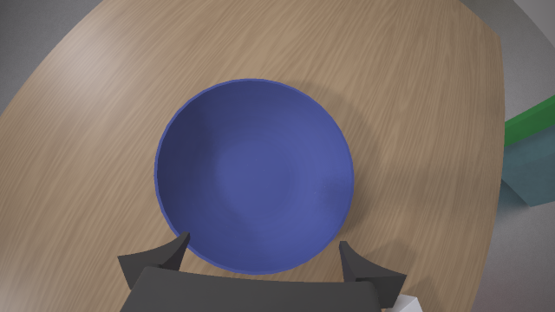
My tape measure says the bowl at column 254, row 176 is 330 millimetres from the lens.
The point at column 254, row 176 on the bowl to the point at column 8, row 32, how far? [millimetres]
2279 millimetres

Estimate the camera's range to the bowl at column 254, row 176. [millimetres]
330 millimetres

